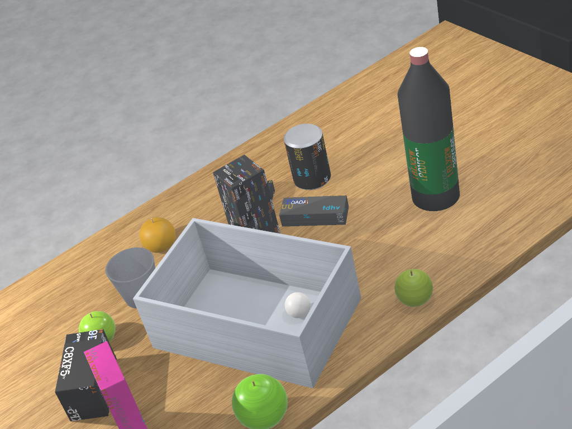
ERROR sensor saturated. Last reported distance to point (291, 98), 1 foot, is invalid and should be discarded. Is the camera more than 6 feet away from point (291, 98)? Yes
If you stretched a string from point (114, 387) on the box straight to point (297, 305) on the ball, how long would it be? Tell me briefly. Just about 1.2 feet.
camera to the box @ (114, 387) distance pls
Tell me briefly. The box @ (114, 387) sits about 4.6 feet away.
